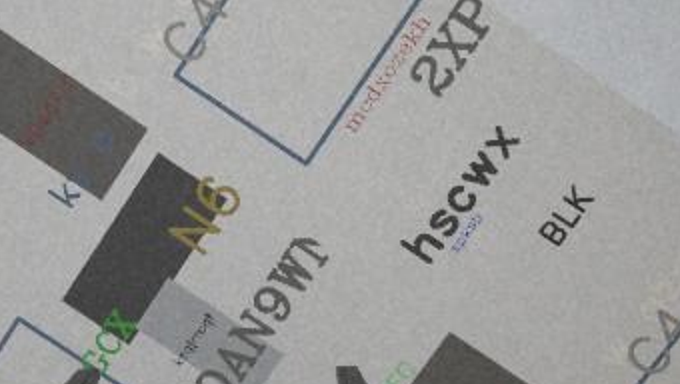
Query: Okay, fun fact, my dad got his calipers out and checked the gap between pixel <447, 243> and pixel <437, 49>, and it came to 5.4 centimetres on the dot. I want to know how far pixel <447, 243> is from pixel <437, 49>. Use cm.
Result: 5.4 centimeters, going by the figure you gave.
